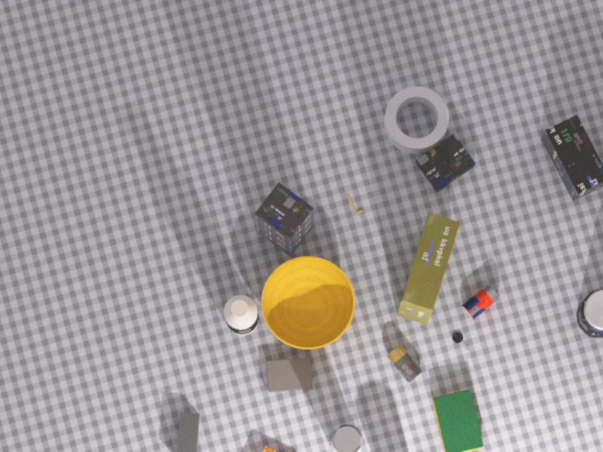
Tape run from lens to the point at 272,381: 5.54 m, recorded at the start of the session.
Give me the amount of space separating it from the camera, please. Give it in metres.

That's 5.54 m.

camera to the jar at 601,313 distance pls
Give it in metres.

The camera is 5.44 m from the jar at 601,313.

